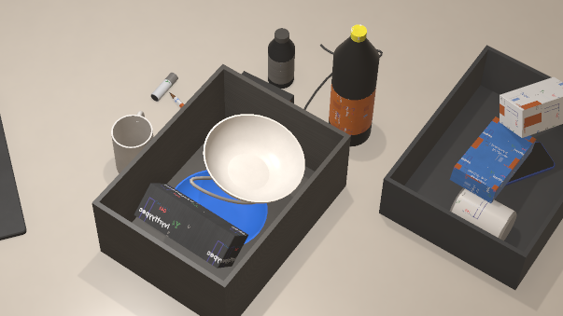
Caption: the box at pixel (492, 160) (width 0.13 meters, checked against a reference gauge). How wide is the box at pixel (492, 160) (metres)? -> 0.13 meters
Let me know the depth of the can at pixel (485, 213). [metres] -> The depth is 3.32 meters.
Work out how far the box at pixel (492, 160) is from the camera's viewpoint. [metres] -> Depth: 3.36 meters.
